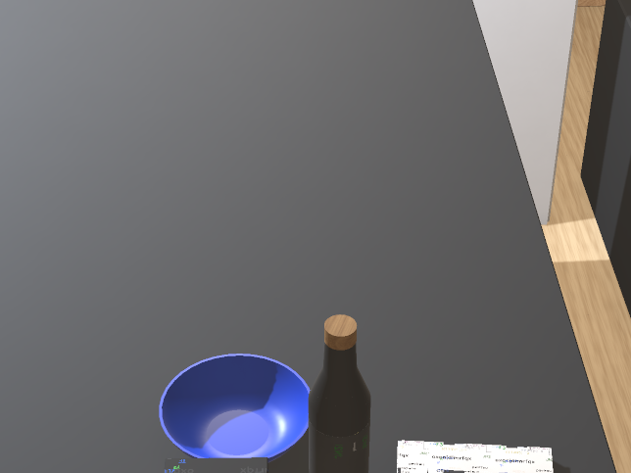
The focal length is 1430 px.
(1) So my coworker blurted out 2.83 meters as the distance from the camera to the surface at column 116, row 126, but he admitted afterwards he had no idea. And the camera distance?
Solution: approximately 1.97 meters
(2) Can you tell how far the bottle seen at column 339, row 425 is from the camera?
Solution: approximately 1.35 meters
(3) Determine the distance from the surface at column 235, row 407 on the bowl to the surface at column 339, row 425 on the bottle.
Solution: approximately 0.22 meters
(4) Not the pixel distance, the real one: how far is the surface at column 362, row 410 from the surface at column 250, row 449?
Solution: approximately 0.19 meters
